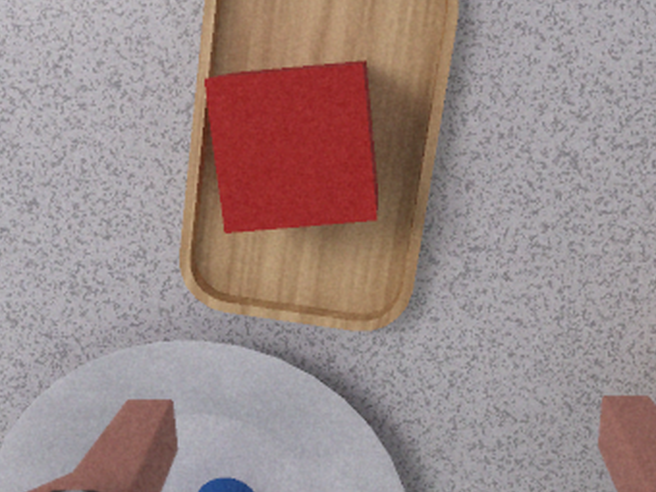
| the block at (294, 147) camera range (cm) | 27.2 |
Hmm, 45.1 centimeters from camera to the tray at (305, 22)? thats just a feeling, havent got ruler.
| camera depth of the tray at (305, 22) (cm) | 31.1 |
